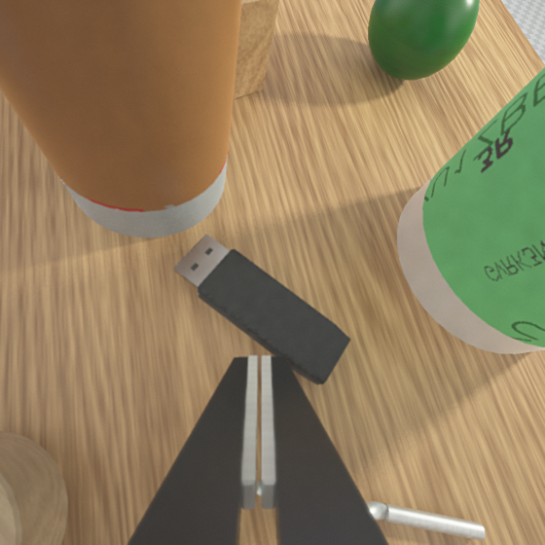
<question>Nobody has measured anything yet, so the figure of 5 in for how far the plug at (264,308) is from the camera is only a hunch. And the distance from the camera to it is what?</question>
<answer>3 in</answer>
